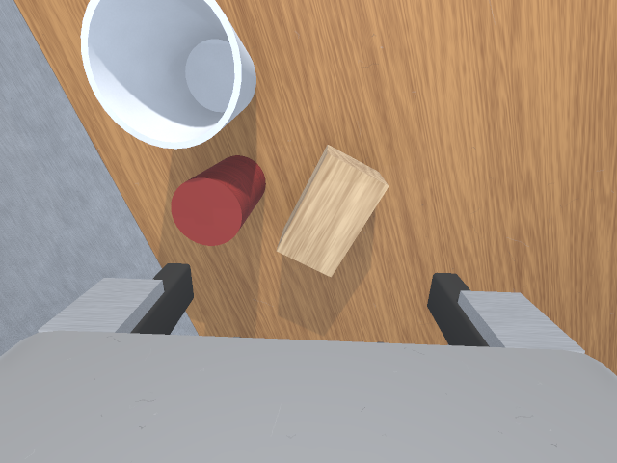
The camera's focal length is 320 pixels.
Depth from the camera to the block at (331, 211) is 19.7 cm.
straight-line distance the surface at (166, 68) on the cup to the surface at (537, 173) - 25.1 cm
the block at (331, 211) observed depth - 19.7 cm
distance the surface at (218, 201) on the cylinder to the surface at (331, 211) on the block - 6.9 cm
